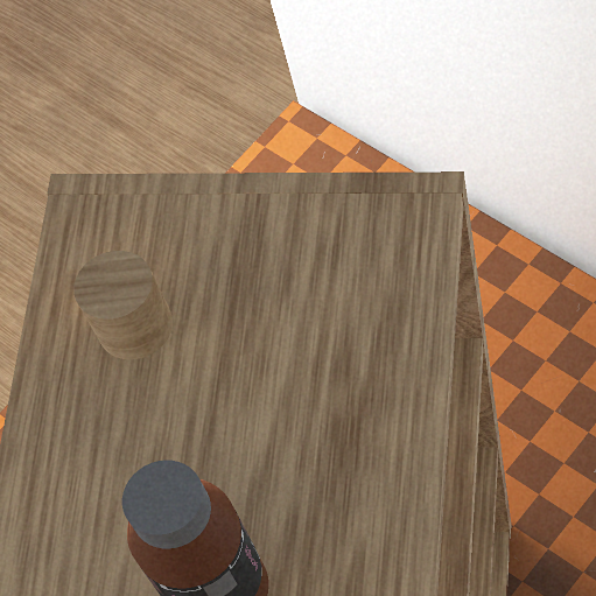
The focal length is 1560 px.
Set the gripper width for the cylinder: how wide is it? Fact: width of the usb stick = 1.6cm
Approximately 3.3cm.
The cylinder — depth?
Approximately 67.3cm.
